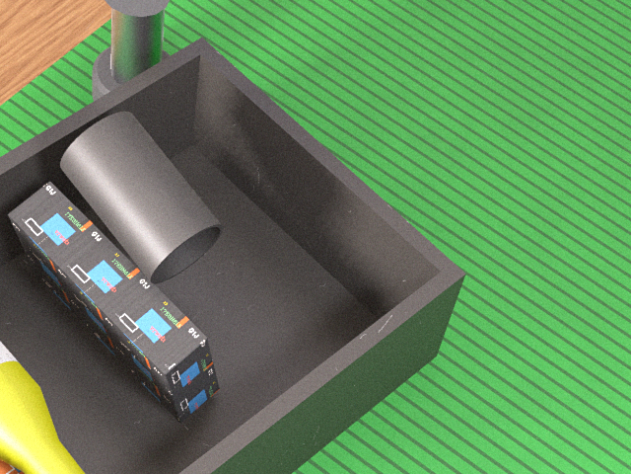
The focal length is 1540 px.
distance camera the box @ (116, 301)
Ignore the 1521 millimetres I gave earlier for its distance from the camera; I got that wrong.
1123 millimetres.
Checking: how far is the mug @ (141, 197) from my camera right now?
Close to 1104 millimetres.
